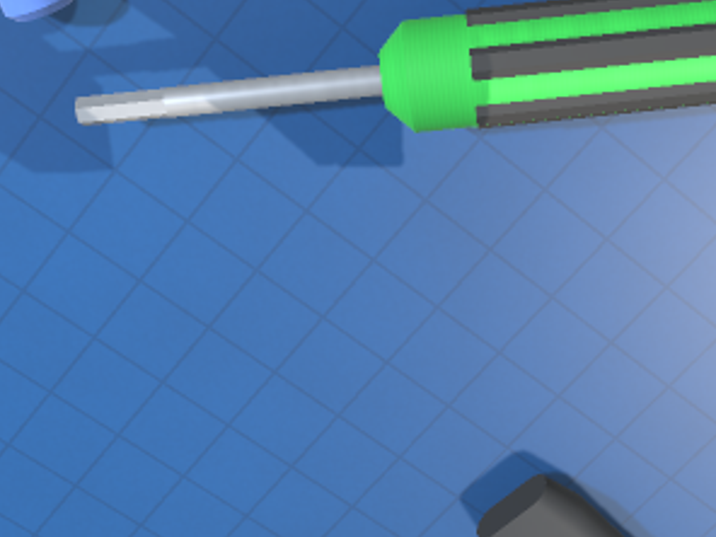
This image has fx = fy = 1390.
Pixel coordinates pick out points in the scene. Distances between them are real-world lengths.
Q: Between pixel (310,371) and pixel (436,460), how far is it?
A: A straight line from pixel (436,460) to pixel (310,371) would be 2.1 cm long.
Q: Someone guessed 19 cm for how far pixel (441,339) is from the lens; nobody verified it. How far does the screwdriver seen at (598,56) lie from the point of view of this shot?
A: Seen from the camera, the screwdriver seen at (598,56) lies at a depth of 14.9 cm.
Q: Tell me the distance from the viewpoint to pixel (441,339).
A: The distance between the lens and pixel (441,339) is 17.9 cm.
